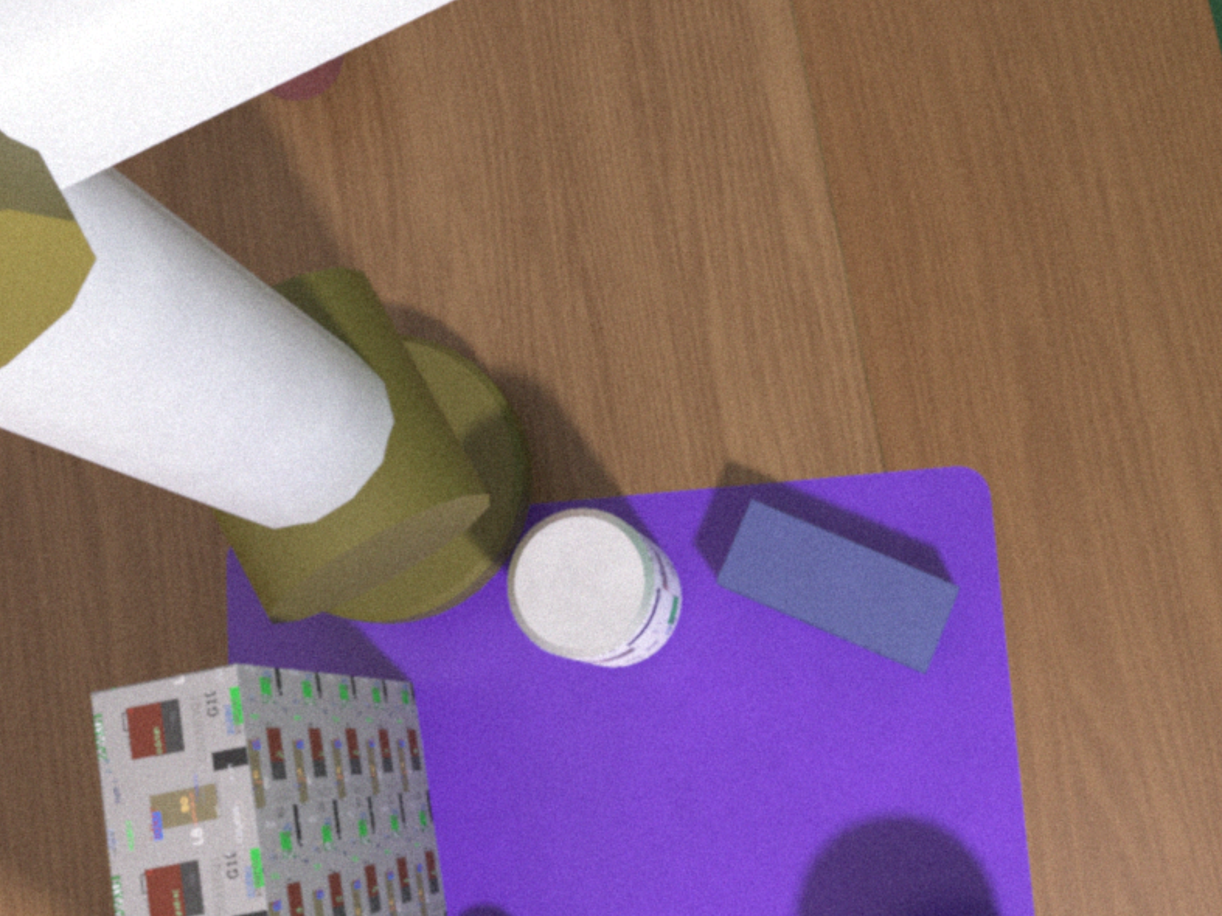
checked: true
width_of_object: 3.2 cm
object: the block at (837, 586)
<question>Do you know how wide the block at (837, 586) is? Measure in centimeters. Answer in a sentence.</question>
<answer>For the block at (837, 586), the width is 3.2 cm.</answer>
